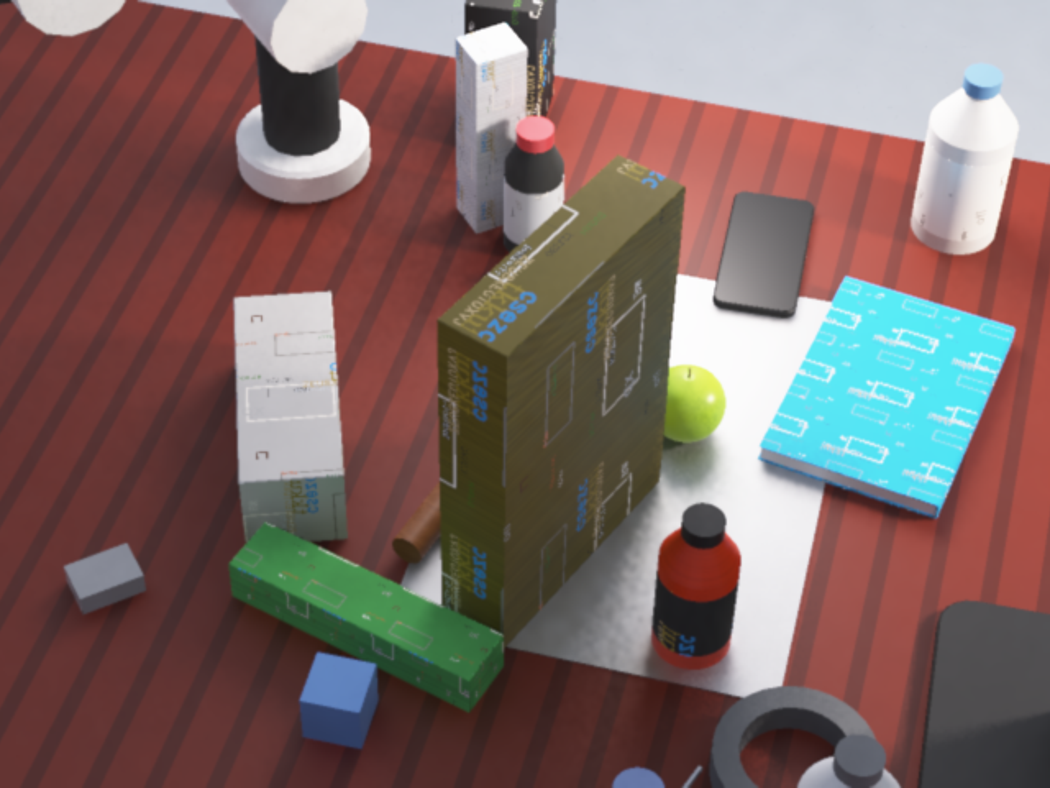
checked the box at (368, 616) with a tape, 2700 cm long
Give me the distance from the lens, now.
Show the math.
2700 cm can't be right, so I'll go by the picture.
True size ≈ 20.5 cm
Edges: (236, 554), (494, 677)
Size in pixels = √((494 − 236)² + (677 − 554)²) = 286 px
Focal length ≈ 2240 px
Depth = focal length × true size ÷ size in pixels = 2240 × 20.5 ÷ 286 = 160.6 cm
